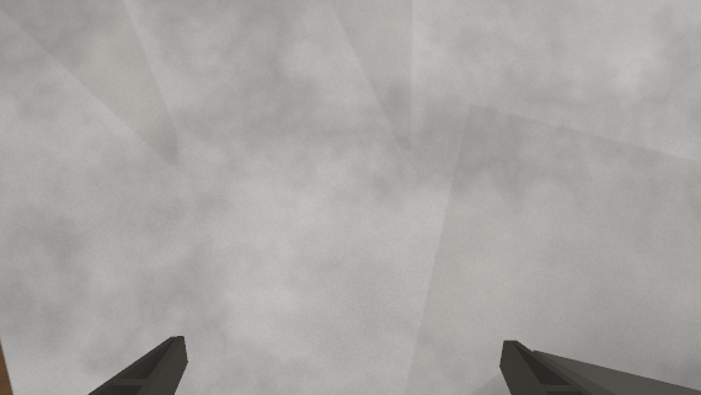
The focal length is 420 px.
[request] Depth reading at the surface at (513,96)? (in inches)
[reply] 6.7
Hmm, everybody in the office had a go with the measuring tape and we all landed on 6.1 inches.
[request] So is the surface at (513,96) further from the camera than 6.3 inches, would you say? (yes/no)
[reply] No.
